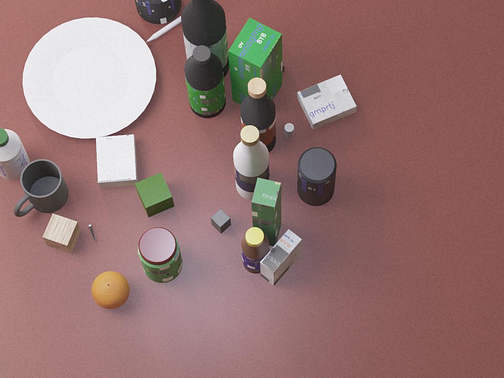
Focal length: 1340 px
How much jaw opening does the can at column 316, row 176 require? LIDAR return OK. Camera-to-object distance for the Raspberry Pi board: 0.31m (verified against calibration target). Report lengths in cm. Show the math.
Depth ≈ 227.1 cm
Edges: (297, 175), (335, 177)
Size in the image = √((335 − 297)² + (177 − 175)²) = 38 px
True size = depth × size in the image ÷ focal length = 227.1 × 38 ÷ 1340 = 6.4 cm
